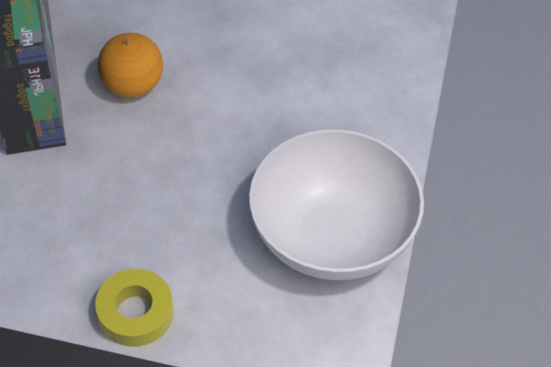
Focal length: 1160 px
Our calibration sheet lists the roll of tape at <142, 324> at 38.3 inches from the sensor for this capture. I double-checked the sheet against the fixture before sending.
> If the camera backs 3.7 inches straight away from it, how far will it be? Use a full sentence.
It works out to 42 inches.
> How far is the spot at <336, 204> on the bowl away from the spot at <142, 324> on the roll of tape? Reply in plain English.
Straight-line distance, the spot at <336, 204> on the bowl to the spot at <142, 324> on the roll of tape: 8.5 inches.
